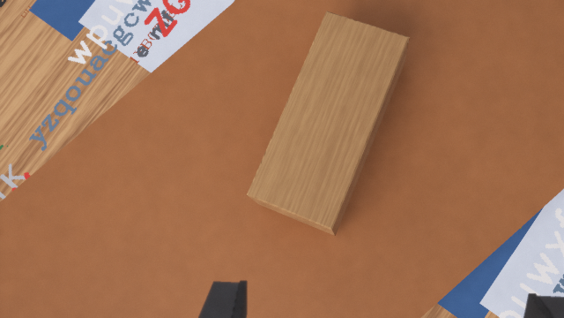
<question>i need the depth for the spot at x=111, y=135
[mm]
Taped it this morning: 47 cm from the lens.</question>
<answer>The depth is 470 mm.</answer>
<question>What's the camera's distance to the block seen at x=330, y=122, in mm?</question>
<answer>The depth is 392 mm.</answer>
